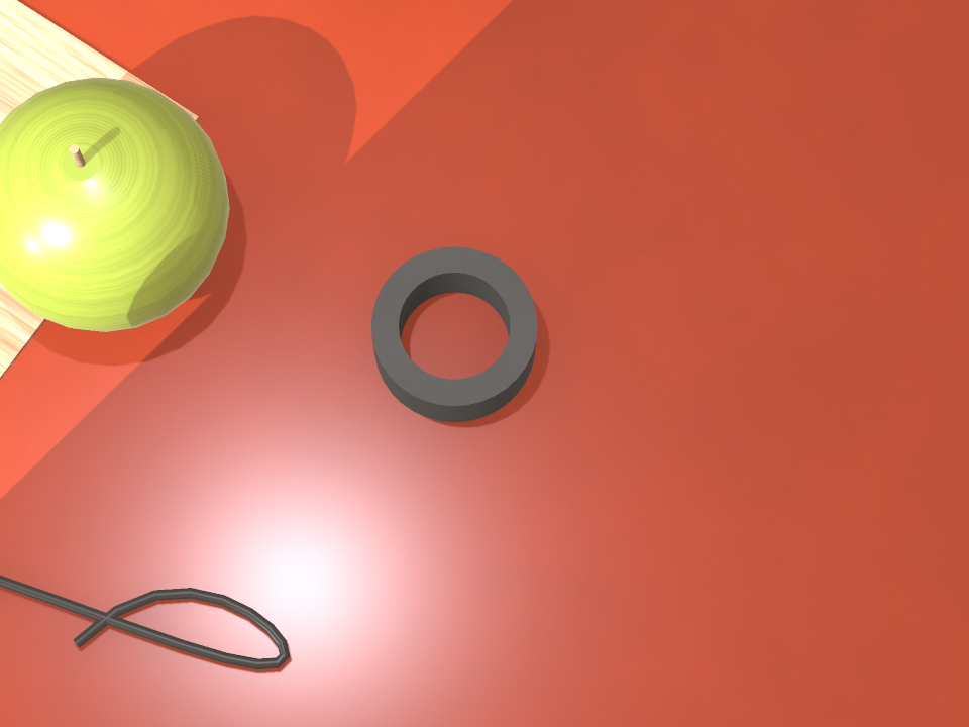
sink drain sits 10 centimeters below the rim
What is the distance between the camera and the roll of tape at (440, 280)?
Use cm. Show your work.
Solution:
Actual span: about 4.7 cm
Opposite edges: (371, 334), (536, 334)
Span in the image = 536 - 371 = 165 px
Focal length: about 2120 px
Distance from the camera = focal length * actual span / span in the image = 2120 * 4.7 / 165 = 60.4 cm
